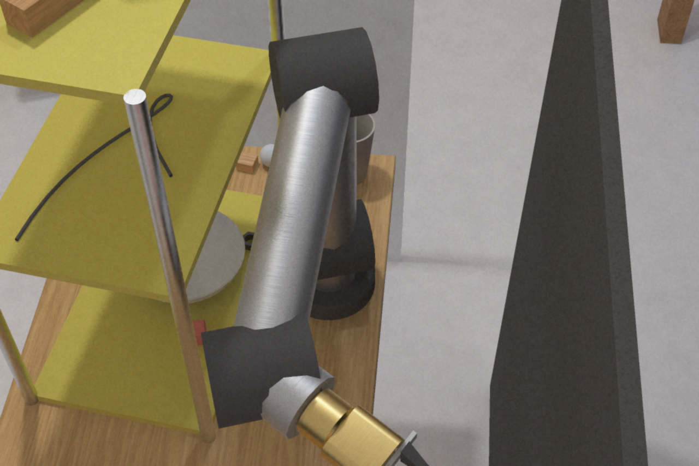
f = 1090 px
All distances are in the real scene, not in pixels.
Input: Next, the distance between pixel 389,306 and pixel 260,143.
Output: 19.5 inches
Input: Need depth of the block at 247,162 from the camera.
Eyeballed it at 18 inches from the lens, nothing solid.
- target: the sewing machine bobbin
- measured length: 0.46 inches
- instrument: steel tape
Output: 70 inches
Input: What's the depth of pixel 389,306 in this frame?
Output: 98.4 inches
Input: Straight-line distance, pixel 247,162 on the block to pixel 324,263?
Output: 12.9 inches
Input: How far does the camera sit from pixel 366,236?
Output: 59.9 inches
